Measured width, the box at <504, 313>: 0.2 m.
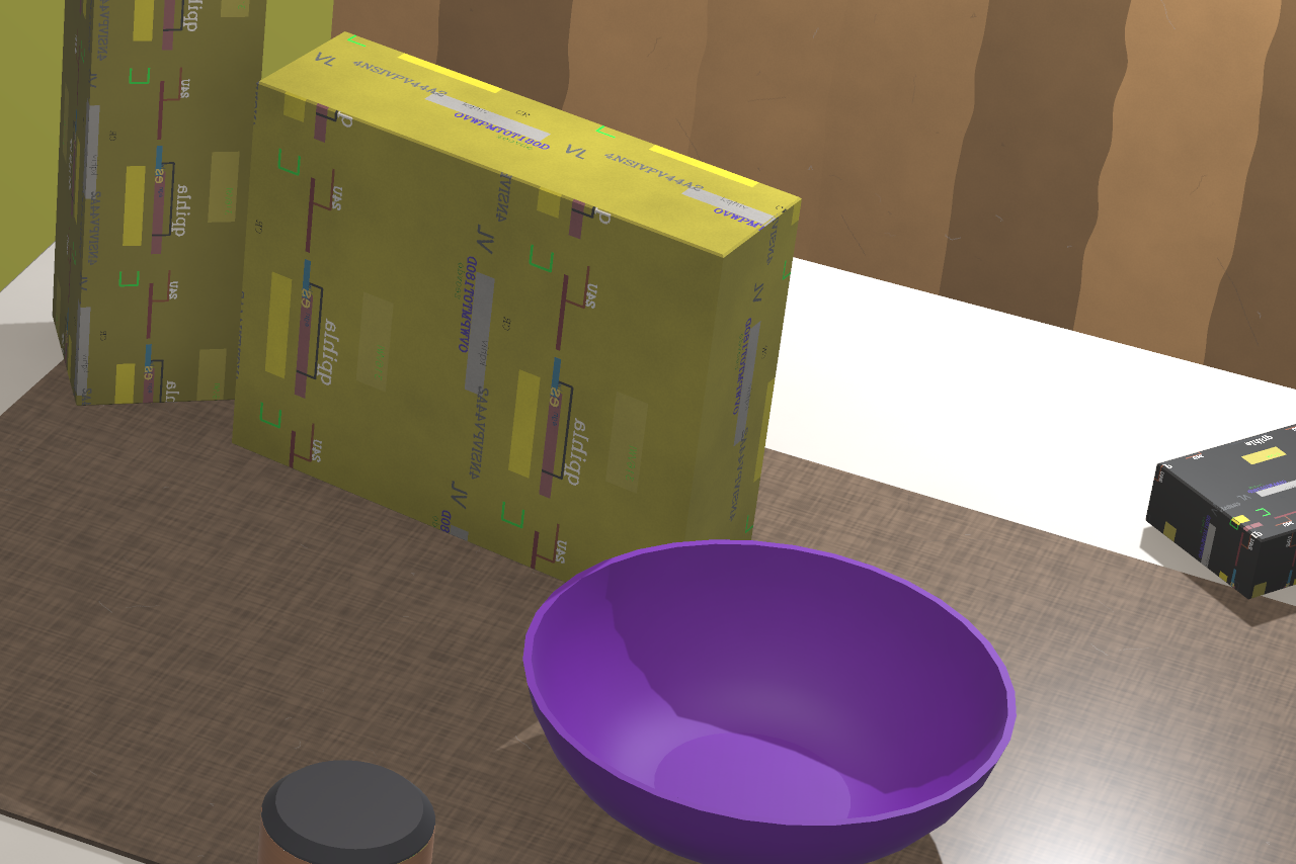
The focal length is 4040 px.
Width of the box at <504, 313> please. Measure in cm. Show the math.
Actual size ≈ 20.0 cm (your figure)
So the width is 20.0 cm.
